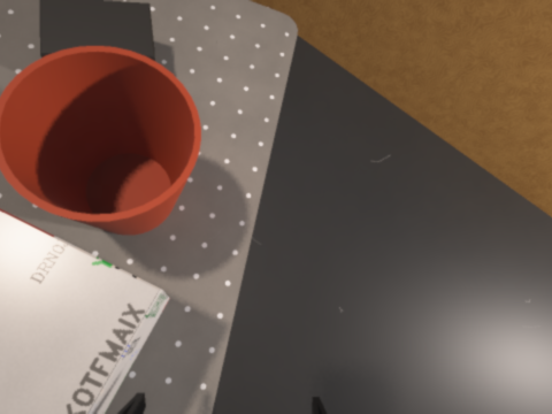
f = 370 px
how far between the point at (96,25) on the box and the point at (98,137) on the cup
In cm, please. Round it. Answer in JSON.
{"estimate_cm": 7}
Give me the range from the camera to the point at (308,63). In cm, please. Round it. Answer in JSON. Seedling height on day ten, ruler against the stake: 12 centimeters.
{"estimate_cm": 31}
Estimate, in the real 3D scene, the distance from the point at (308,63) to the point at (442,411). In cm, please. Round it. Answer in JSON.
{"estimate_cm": 28}
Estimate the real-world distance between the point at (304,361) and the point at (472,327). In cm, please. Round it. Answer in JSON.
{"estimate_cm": 14}
